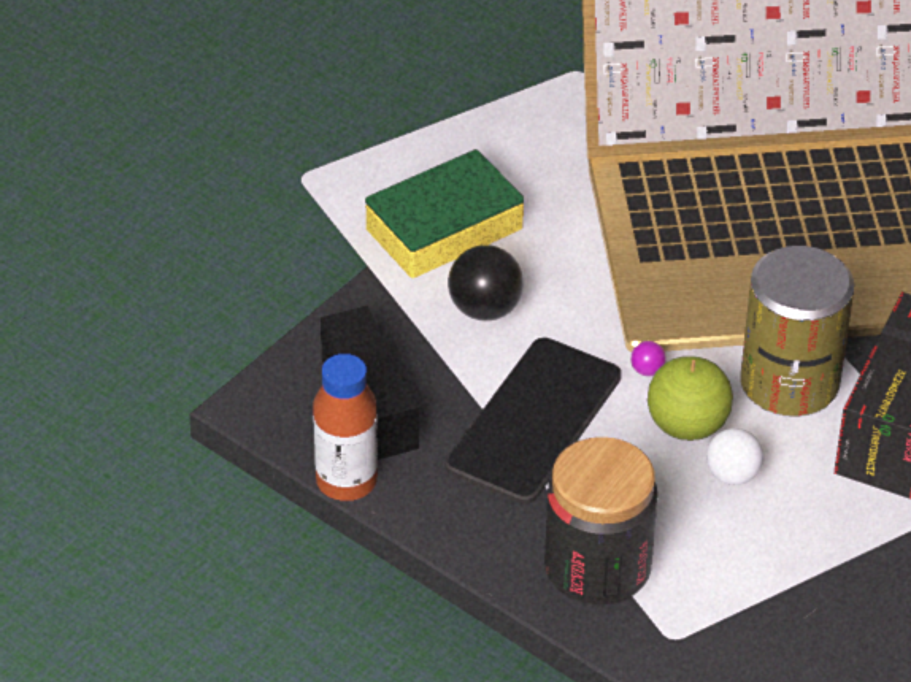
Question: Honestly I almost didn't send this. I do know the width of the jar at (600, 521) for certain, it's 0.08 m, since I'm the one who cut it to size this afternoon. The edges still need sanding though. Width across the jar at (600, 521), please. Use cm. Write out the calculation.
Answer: Real size = 8.0 cm (as stated)
There's nothing to calculate: the width is 8.0 cm.
